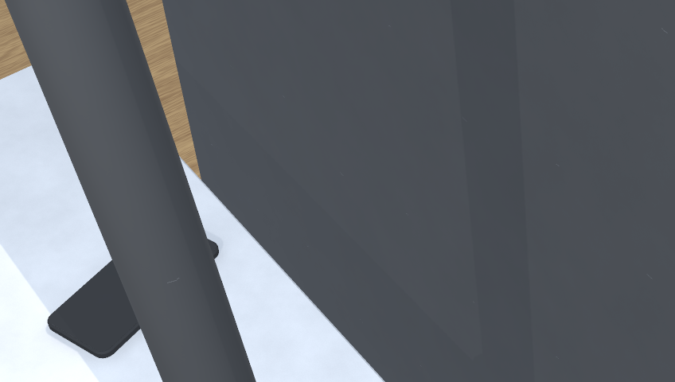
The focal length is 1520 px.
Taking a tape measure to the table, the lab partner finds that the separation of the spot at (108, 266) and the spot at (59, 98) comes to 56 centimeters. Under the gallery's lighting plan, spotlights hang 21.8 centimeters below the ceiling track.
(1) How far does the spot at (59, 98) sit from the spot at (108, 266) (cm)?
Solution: 56
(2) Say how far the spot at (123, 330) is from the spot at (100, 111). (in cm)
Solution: 52
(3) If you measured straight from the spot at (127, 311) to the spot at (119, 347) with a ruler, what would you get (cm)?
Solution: 2.7
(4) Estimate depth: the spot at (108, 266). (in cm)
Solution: 103.7
